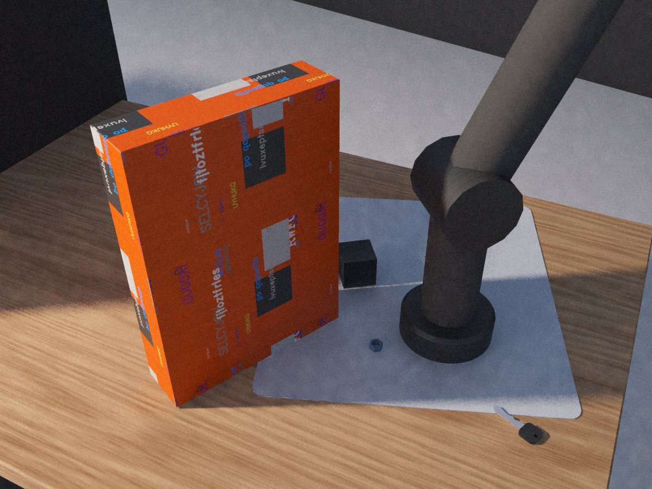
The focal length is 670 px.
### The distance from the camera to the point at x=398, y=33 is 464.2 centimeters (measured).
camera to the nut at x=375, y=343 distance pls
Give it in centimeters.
83.2

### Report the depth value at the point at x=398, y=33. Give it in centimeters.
464.2

